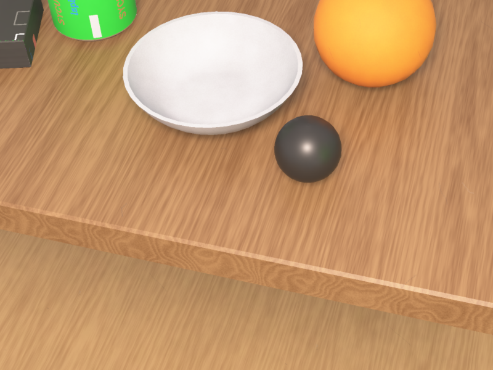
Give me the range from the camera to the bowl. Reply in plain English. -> Measured from the camera, the bowl is 64.5 cm away.
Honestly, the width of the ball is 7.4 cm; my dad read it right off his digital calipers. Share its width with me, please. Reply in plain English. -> The ball measures 7.4 cm across.
